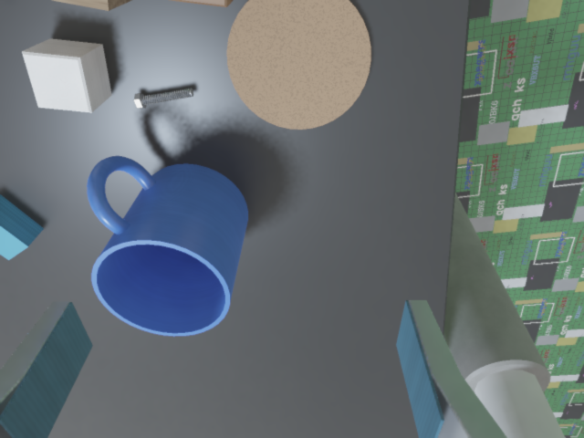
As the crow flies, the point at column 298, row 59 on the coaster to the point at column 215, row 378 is 15 inches.
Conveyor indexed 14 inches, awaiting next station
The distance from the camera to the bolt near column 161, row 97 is 10.6 inches.
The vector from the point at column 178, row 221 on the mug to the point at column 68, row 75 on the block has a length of 4.2 inches.
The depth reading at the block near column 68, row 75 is 9.3 inches.
